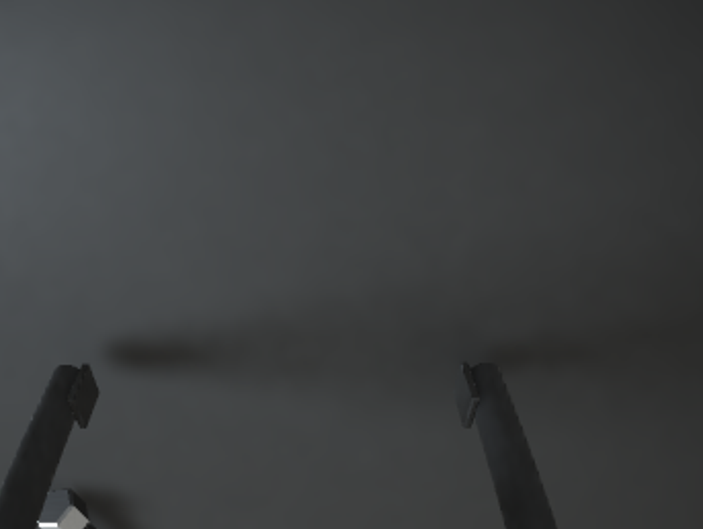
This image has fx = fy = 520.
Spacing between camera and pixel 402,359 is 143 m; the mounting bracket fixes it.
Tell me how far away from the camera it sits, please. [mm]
Roughly 143 mm. The 143 m figure must have the wrong number or unit.
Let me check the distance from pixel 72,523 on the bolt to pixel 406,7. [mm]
205 mm
